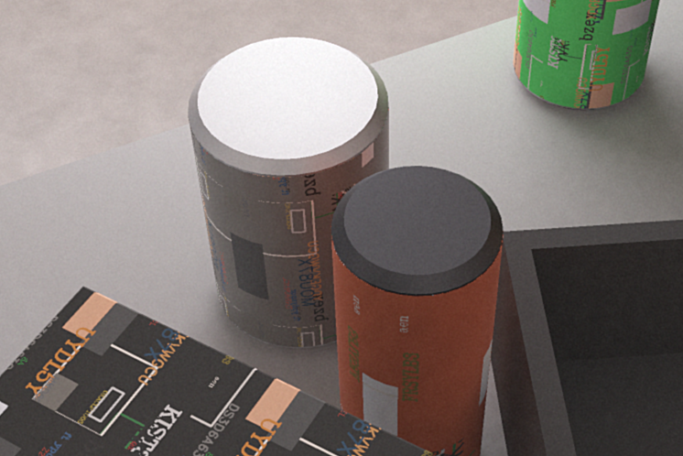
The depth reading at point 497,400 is 19.2 inches.
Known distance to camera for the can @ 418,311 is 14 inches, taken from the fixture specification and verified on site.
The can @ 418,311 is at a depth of 14 inches.
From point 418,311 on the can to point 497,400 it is 5.2 inches.
